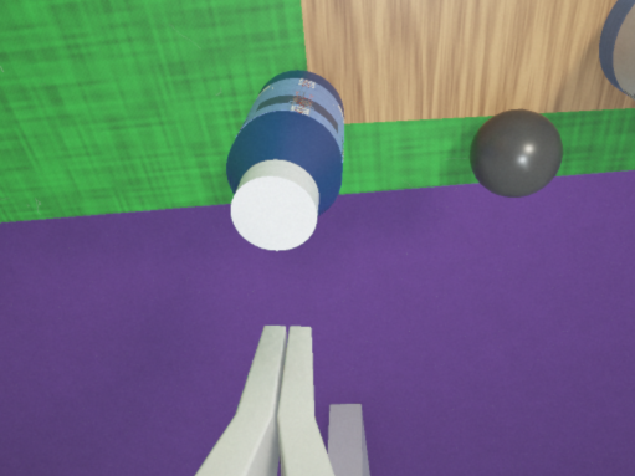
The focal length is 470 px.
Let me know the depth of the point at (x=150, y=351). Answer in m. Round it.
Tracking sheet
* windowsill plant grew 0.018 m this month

It's roughly 1.6 m from the lens.

